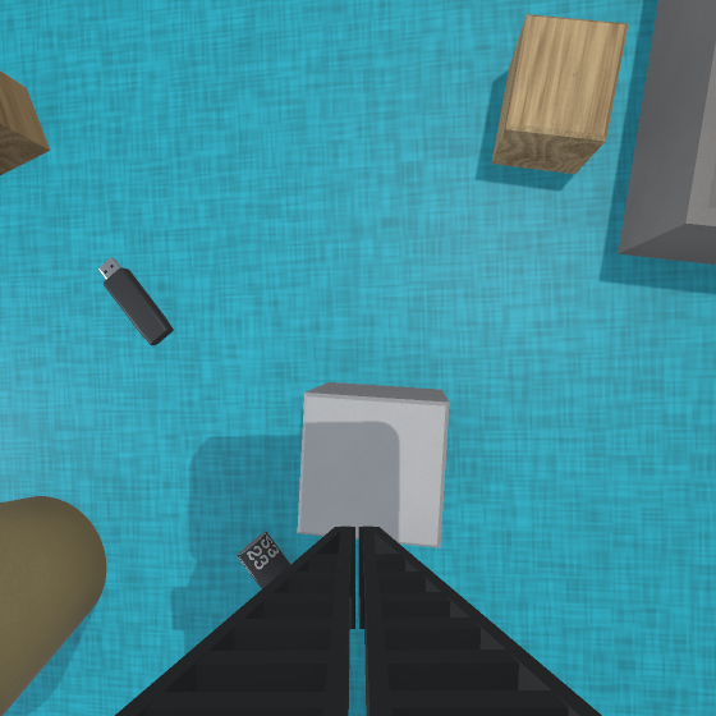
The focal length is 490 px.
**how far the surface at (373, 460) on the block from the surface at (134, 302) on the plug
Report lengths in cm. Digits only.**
12.1

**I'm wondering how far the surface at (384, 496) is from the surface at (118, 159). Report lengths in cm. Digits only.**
17.6

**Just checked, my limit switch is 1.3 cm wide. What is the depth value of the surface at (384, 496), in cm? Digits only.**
15

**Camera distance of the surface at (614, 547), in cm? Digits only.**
18.6

